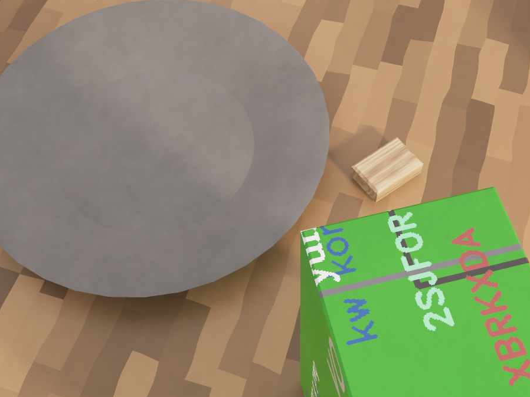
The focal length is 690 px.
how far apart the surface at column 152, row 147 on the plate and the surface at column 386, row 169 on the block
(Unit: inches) 5.4 in.
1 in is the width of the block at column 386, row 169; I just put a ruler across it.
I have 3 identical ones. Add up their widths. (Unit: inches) 3 in.
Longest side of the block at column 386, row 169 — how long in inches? 1.5 in.
